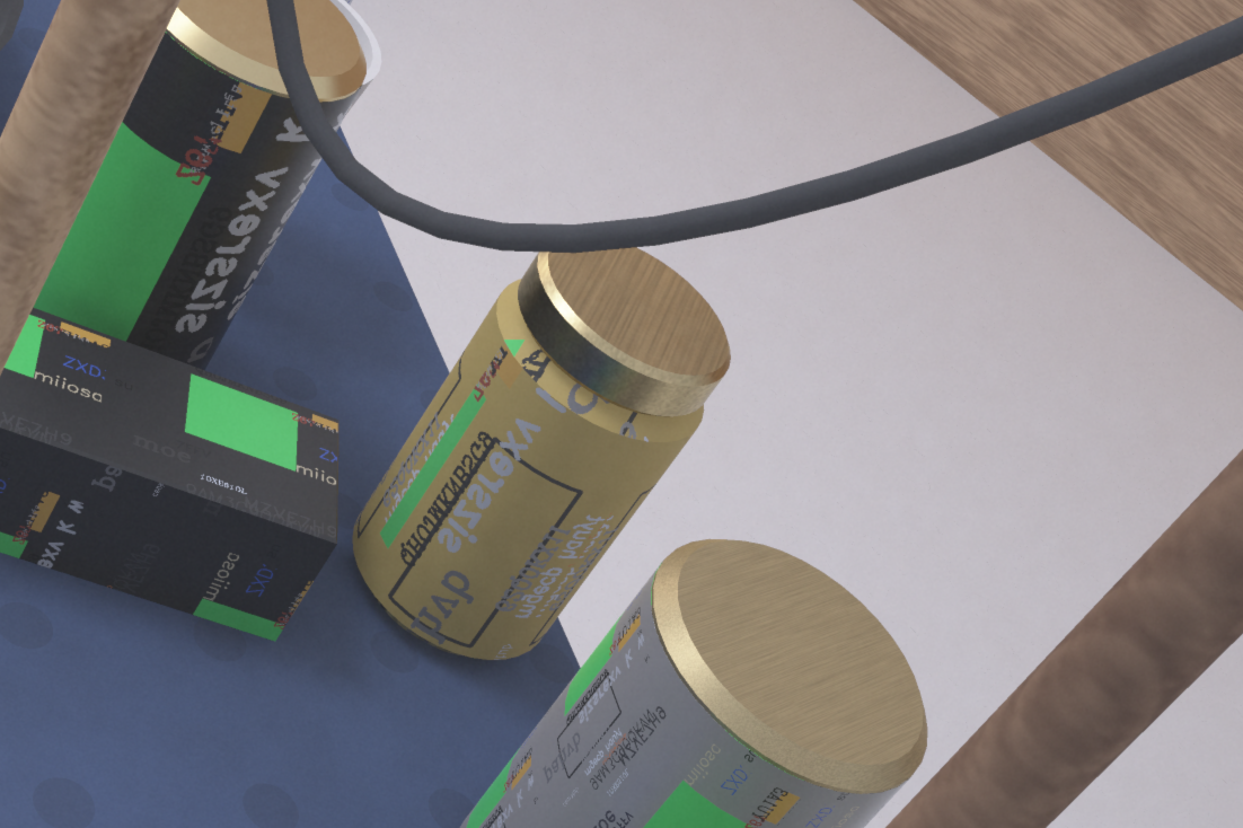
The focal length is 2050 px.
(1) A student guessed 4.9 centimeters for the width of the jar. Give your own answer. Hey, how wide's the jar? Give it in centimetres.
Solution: Approx. 6.2 centimeters
